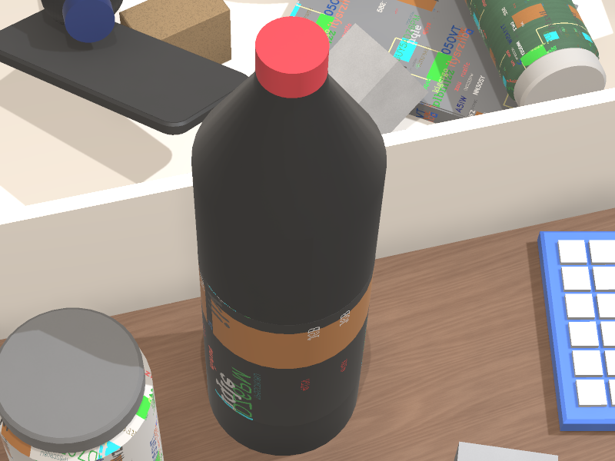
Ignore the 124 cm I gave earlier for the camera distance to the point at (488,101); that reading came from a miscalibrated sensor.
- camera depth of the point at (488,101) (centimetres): 94
